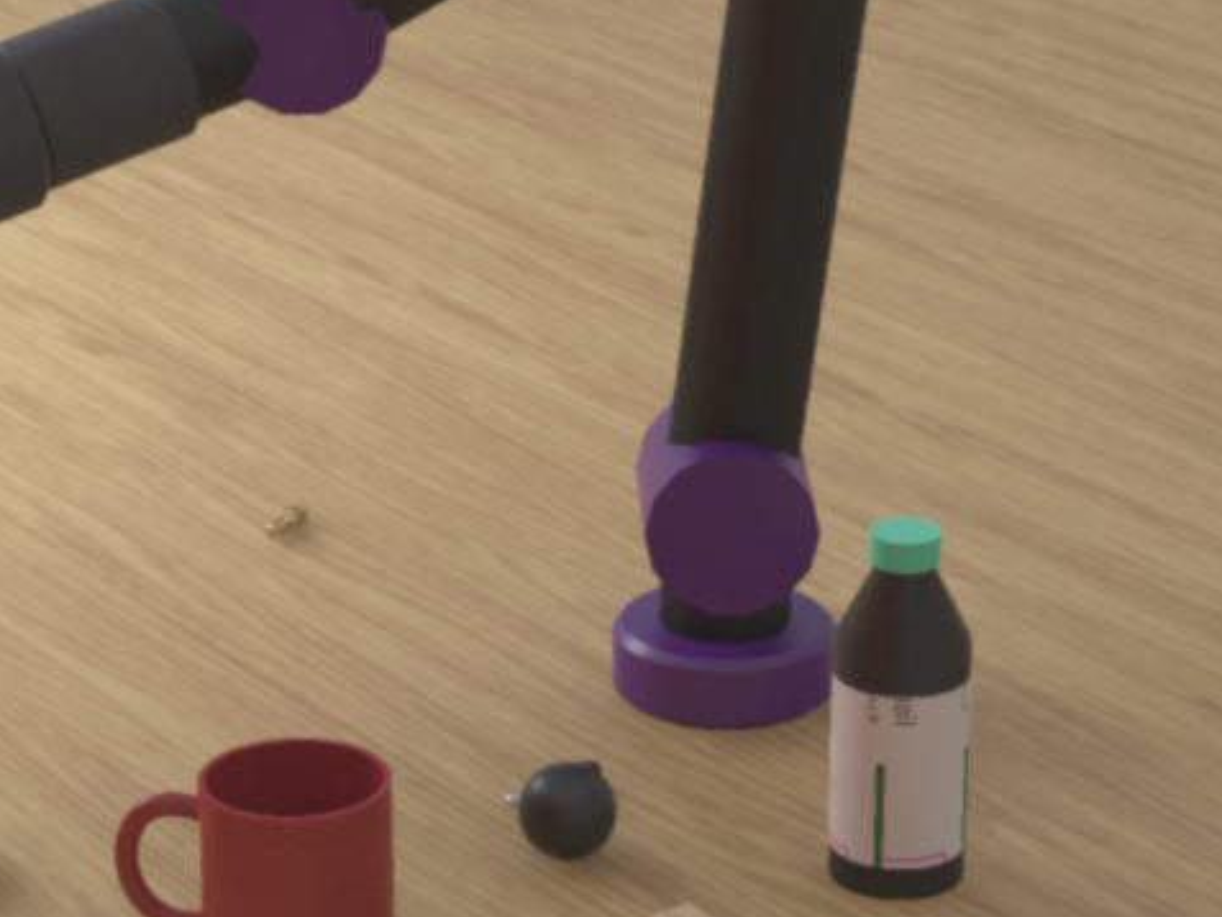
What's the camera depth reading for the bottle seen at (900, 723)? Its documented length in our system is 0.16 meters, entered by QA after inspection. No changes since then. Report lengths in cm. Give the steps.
Real size = 16.0 cm, as given
Endpoints: (894, 900), (907, 519)
Size in pixels = √((907 - 894)² + (900 - 519)²) = 381 px
Focal length ≈ 4450 px
Distance = focal length · real size / size in pixels = 4450 · 16.0 / 381 = 186.9 cm
